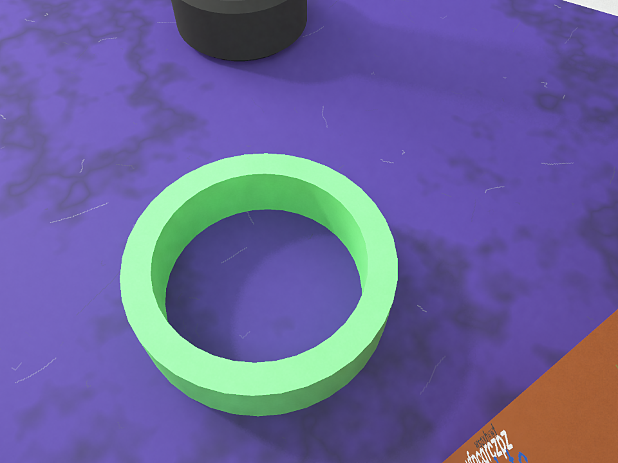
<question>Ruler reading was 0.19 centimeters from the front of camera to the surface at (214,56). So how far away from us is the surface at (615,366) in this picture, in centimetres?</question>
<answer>8.1 centimeters.</answer>
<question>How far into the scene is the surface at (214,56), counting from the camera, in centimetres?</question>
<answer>Roughly 27.9 centimeters. The 0.19 centimeters figure must have the wrong number or unit.</answer>
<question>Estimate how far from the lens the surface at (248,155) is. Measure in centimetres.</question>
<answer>21.8 centimeters.</answer>
